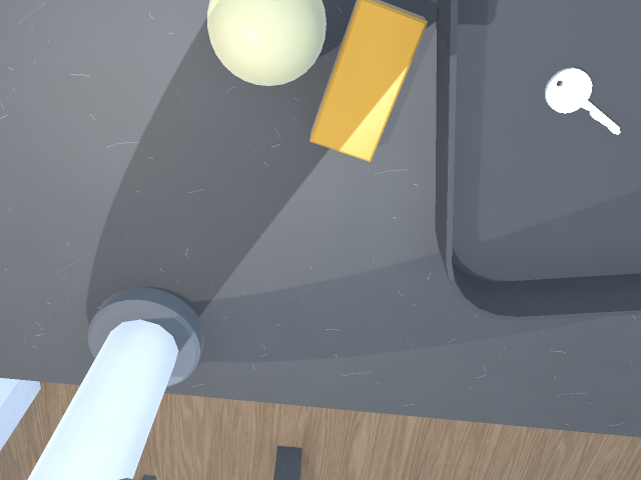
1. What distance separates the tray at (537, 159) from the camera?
The camera is 386 millimetres from the tray at (537, 159).
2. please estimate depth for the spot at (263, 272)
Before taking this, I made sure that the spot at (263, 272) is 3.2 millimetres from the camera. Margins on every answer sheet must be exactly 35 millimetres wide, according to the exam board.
3.2 millimetres can't be right. It looks like about 439 millimetres.
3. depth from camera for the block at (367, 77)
341 millimetres.
